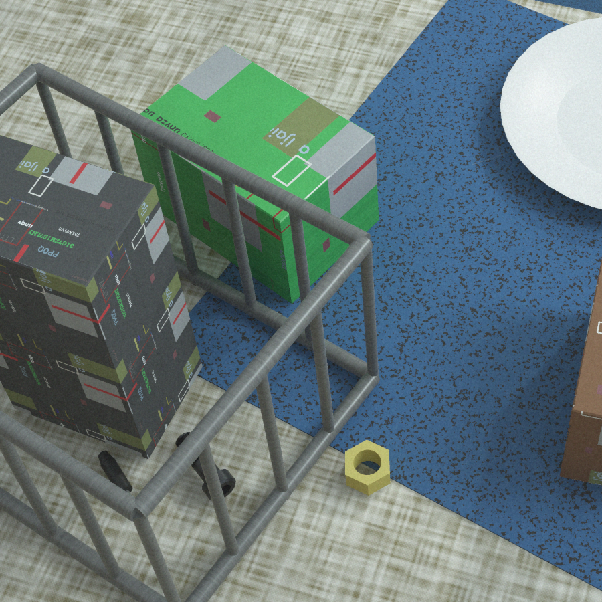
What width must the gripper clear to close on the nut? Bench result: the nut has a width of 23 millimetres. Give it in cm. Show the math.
Real size = 2.3 cm (given)
No estimate is needed, so the answer is 2.3 cm.
